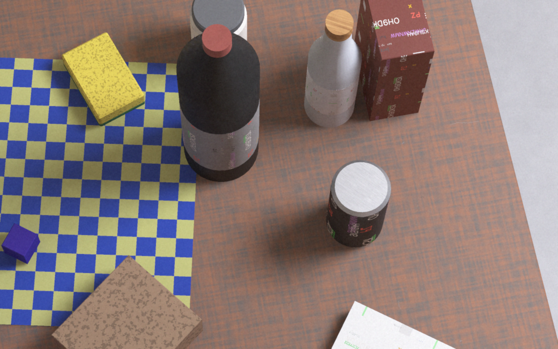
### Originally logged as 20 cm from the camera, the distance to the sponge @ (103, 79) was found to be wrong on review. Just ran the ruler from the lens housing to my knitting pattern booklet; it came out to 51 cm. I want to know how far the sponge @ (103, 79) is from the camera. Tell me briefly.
Approximately 195 cm.

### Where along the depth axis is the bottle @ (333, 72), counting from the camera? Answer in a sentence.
It's 183 cm away.

